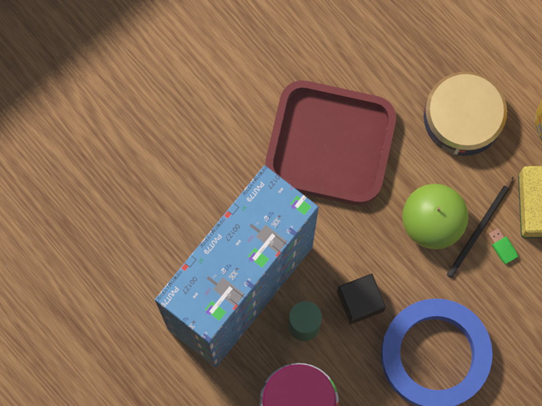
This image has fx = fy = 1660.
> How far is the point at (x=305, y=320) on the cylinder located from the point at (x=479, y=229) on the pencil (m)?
Around 0.22 m
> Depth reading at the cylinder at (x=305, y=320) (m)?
Around 1.66 m
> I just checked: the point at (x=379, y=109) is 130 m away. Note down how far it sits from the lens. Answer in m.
That 130 m doesn't fit this picture. I'd estimate 1.77 m.
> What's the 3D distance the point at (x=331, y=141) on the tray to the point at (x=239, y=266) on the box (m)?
Around 0.28 m
